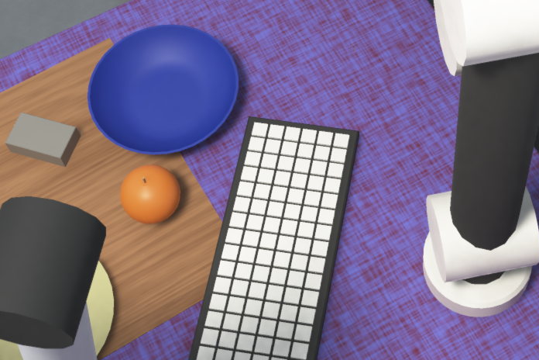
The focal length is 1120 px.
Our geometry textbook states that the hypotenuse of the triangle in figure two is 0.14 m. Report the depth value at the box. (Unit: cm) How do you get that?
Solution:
Actual size ≈ 7.4 cm
Endpoints: (11, 130), (74, 148)
Size in the image = √((74 - 11)² + (148 - 130)²) = 66 px
Distance from the camera = focal length · actual size / size in the image = 1120 · 7.4 / 66 = 125.6 cm
